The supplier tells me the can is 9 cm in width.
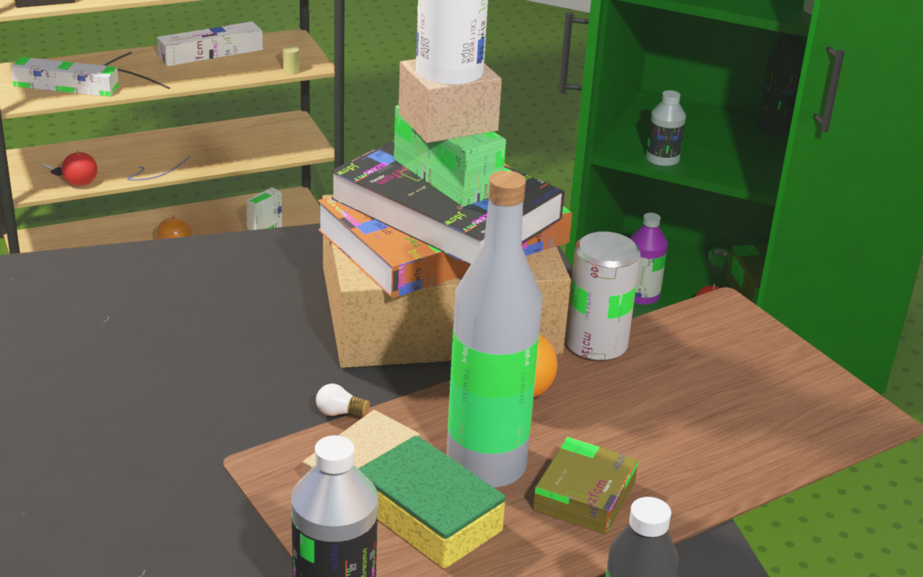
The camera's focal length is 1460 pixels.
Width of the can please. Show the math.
Real span = 9.0 cm (as stated)
There's nothing to calculate: the width is 9.0 cm.
